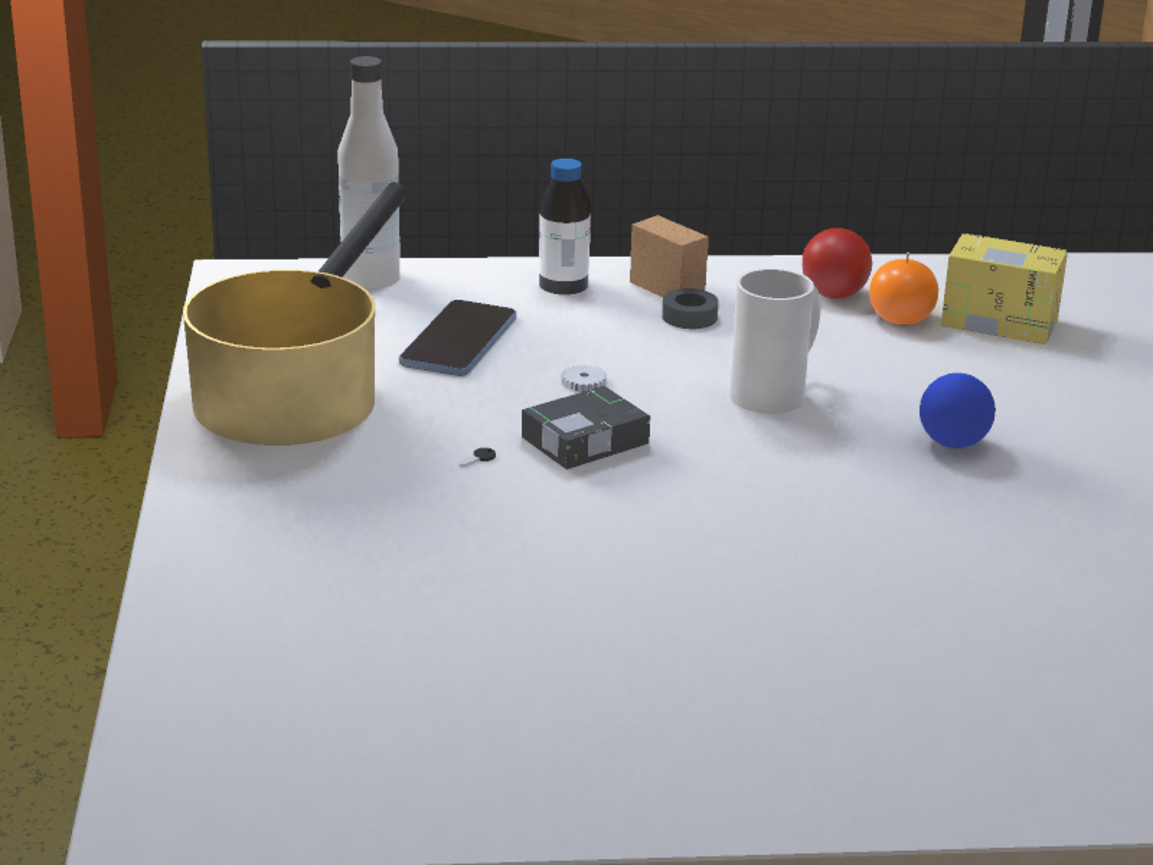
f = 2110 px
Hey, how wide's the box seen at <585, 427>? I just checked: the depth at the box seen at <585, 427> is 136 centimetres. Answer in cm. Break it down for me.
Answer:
Distance from the camera = 136.0 cm (given)
Edge pixels: (531, 443), (640, 410)
Apparent size = √((640 − 531)² + (443 − 410)²) = 114 px
True size = distance from the camera × apparent size / focal length = 136.0 × 114 / 2110 = 7.3 cm
